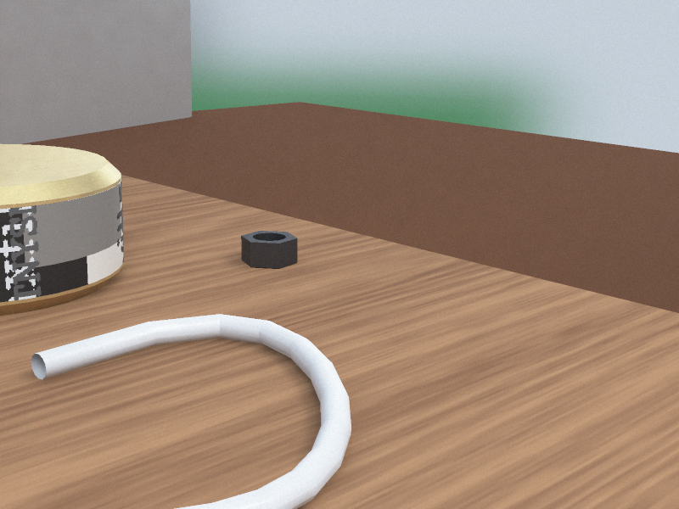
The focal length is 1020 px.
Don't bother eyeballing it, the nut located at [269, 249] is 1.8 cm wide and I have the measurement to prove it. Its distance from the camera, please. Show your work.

True size ~ 1.8 cm (given)
Edges: (241, 249), (296, 249)
Size in pixels = 296 - 241 = 55 px
Depth = focal length * true size / size in pixels = 1020 * 1.8 / 55 = 33.4 cm
